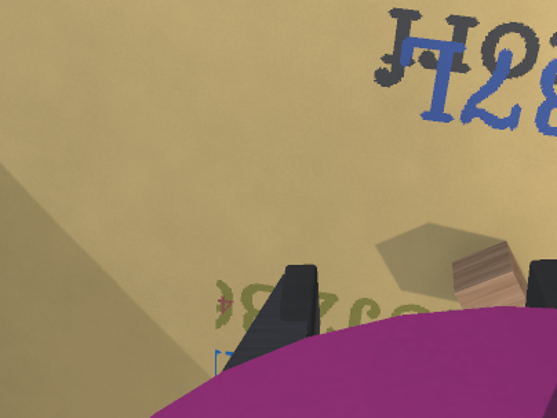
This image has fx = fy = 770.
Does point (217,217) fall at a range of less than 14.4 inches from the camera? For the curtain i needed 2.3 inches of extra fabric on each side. yes
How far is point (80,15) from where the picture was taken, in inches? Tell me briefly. Maybe 9.7 inches.
